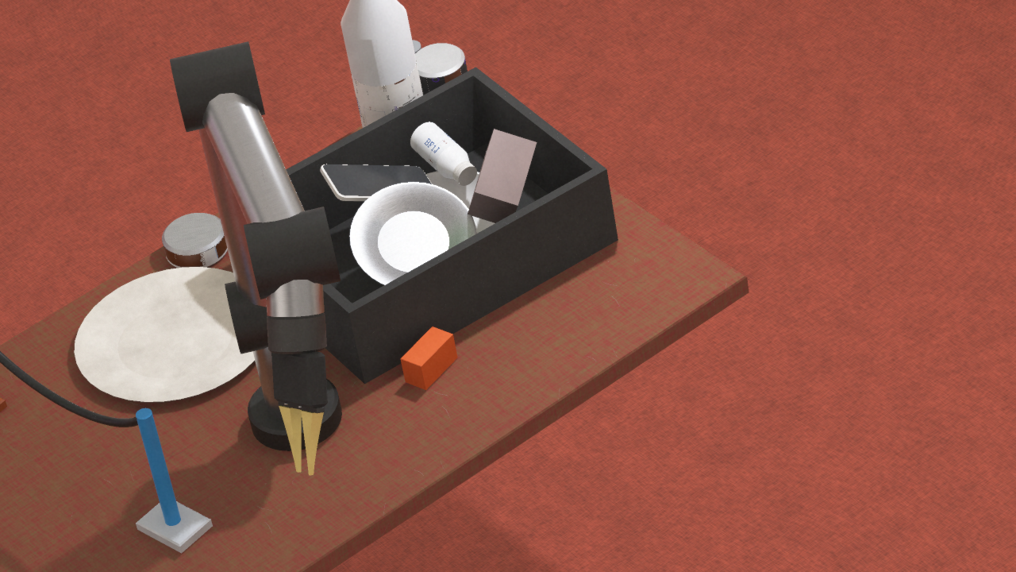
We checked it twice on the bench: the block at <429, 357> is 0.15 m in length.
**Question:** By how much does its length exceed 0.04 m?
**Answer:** 0.11 m.

